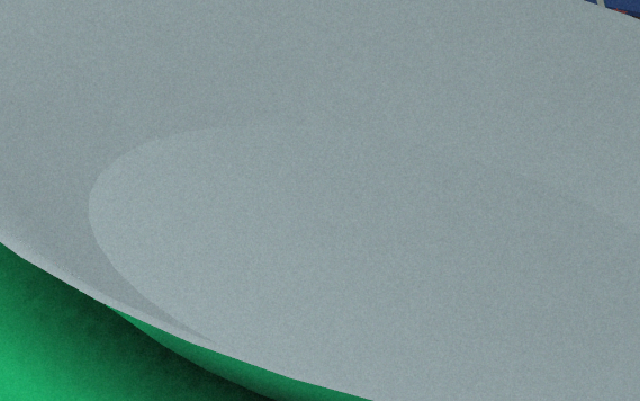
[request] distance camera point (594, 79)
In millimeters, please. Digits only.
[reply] 1111
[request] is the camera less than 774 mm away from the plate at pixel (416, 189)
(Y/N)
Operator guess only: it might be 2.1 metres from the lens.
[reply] N
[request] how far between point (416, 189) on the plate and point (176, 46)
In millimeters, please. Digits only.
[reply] 56
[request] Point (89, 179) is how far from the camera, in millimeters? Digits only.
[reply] 1046
